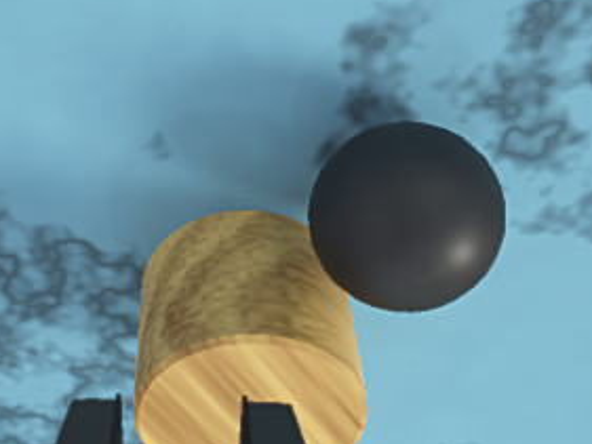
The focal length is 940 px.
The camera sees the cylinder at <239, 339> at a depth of 0.19m.
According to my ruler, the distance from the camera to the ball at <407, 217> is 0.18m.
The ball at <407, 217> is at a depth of 0.18m.
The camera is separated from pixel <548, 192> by 0.22m.
